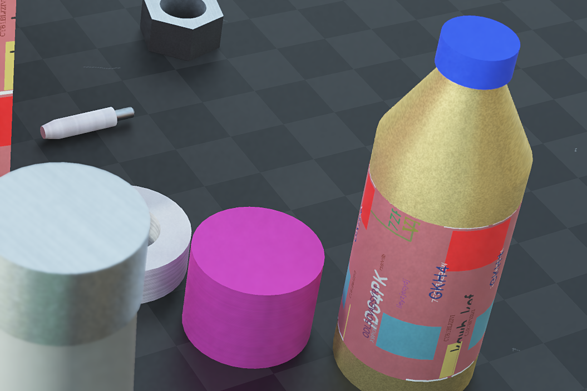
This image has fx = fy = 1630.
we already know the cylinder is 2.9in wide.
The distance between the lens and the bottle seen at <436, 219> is 33in.
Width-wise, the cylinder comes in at 2.9in.
